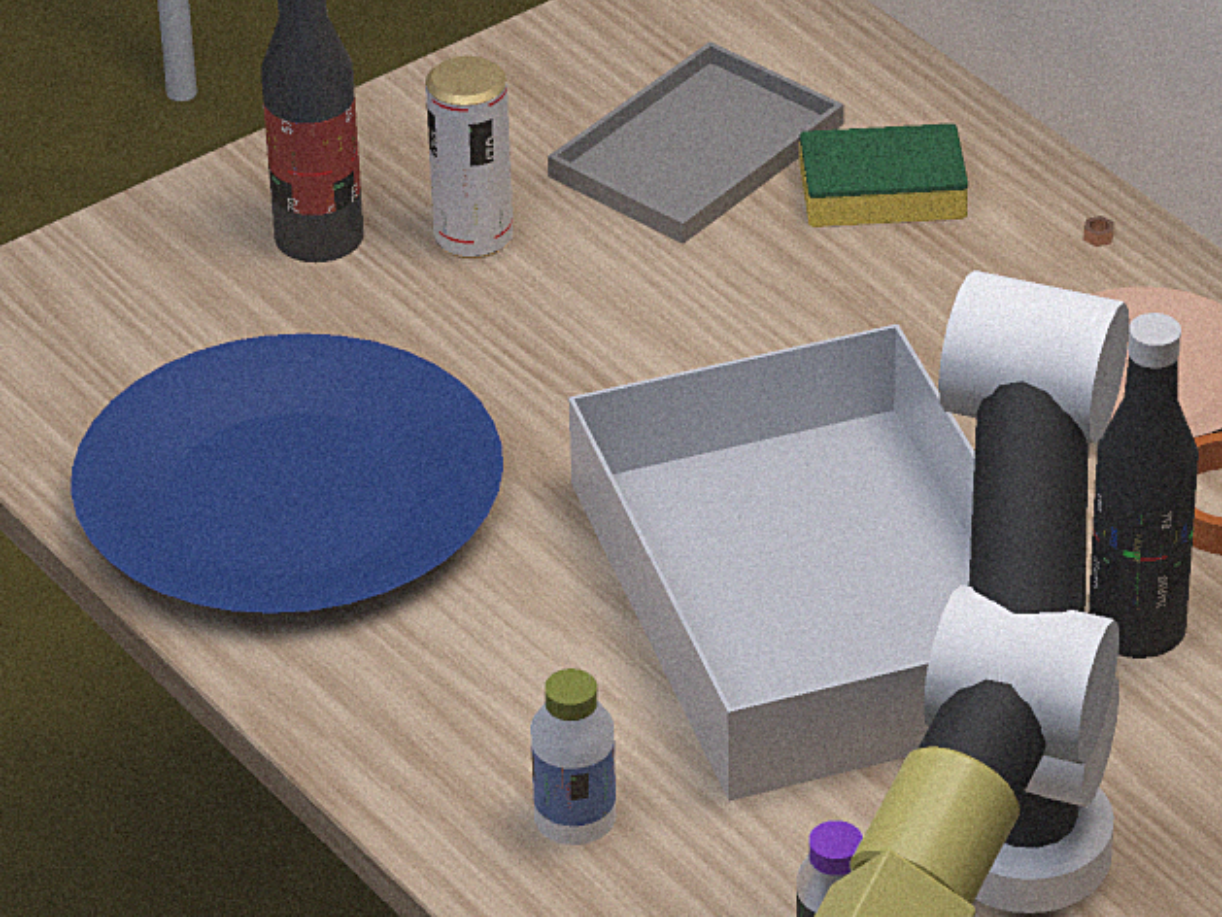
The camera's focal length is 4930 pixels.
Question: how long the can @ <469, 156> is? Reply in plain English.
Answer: My estimate is 0.5 feet.

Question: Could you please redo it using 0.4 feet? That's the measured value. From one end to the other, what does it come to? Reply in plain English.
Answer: It's 0.4 feet, as stated.

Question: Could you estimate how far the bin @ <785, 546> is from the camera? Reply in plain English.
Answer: 8.8 feet.

